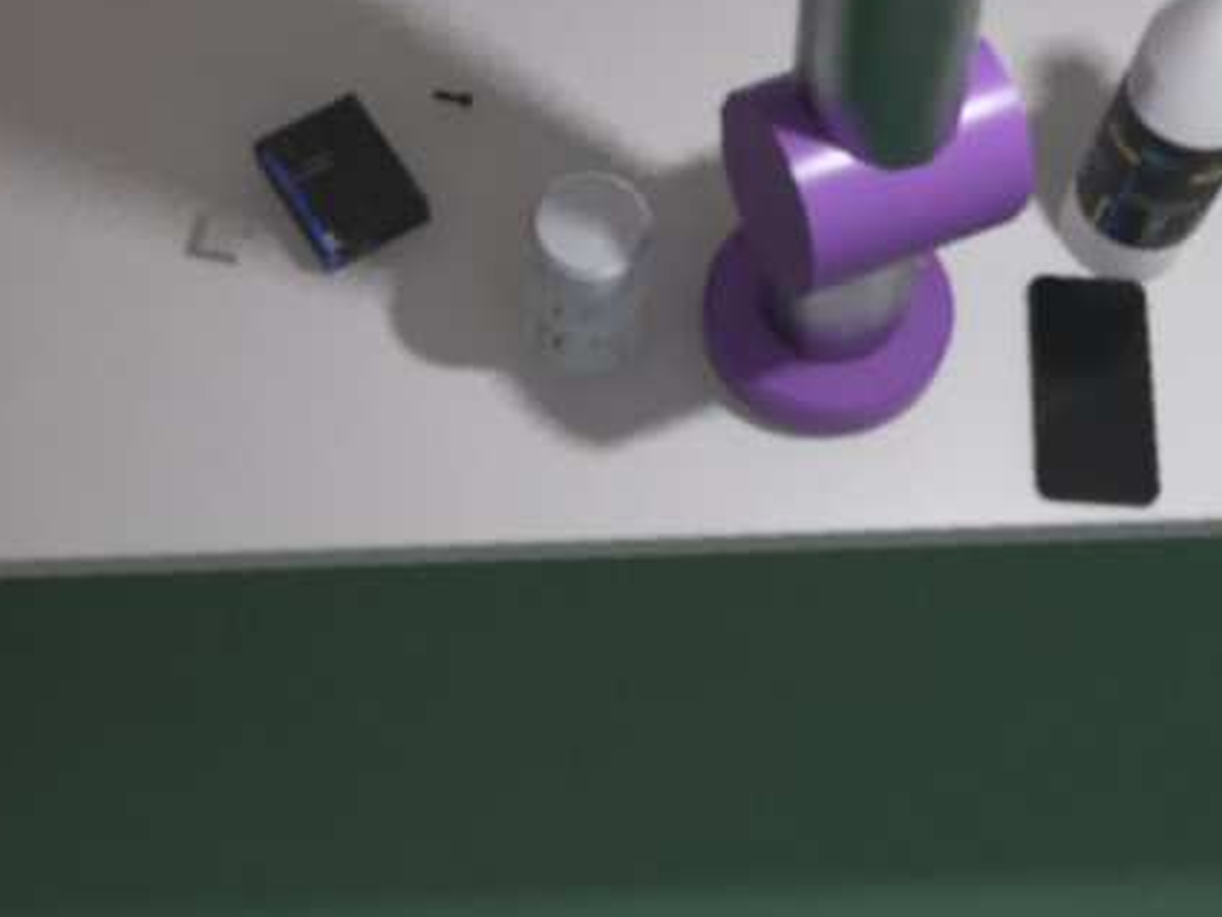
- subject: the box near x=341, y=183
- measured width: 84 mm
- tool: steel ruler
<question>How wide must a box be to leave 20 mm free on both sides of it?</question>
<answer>124 mm.</answer>
